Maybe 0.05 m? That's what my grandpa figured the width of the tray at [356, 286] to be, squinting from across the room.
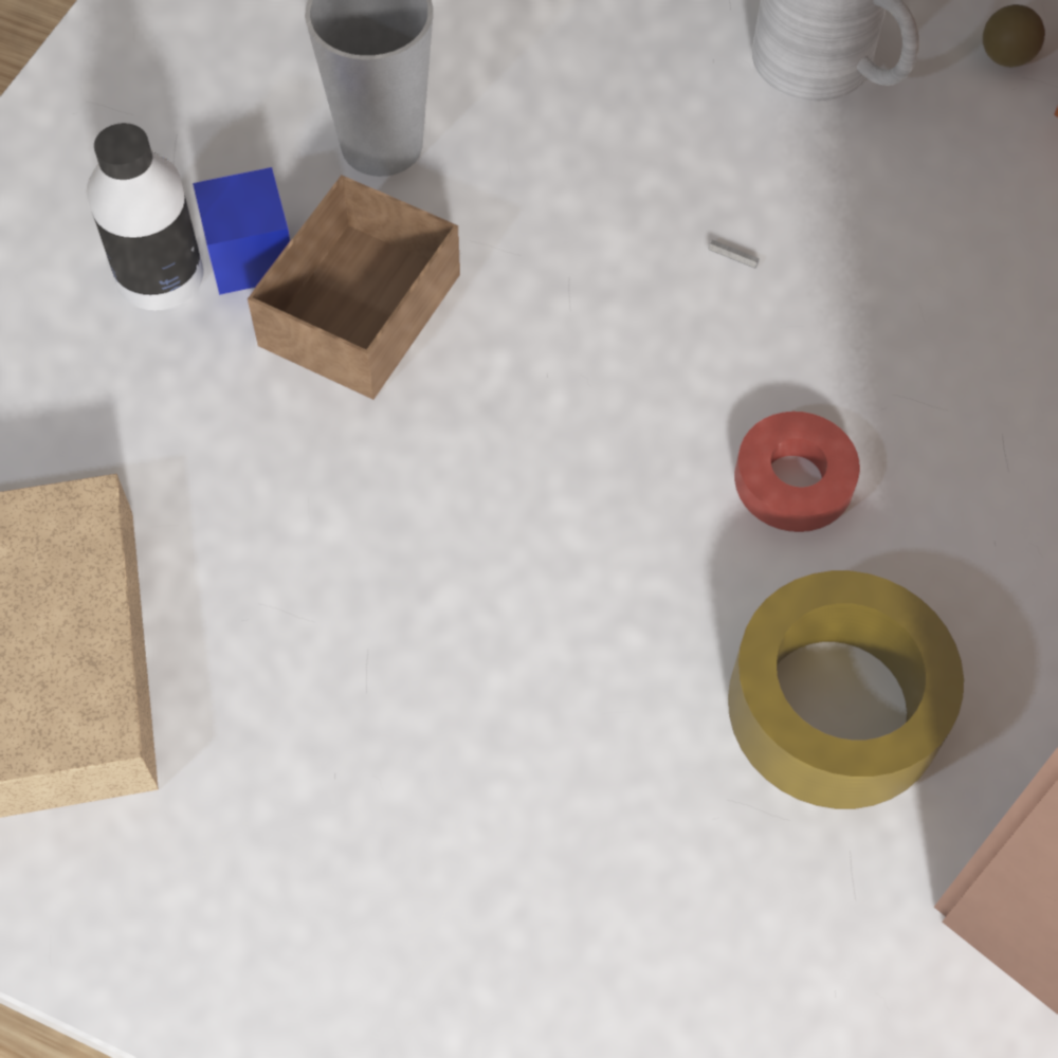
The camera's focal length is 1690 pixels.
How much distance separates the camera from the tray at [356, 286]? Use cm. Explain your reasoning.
Physical size ≈ 9.2 cm
Endpoints: (292, 240), (422, 330)
Size in the image = √((422 − 292)² + (330 − 240)²) = 158 px
Distance from the camera = focal length × physical size / size in the image = 1690 × 9.2 / 158 = 98.4 cm
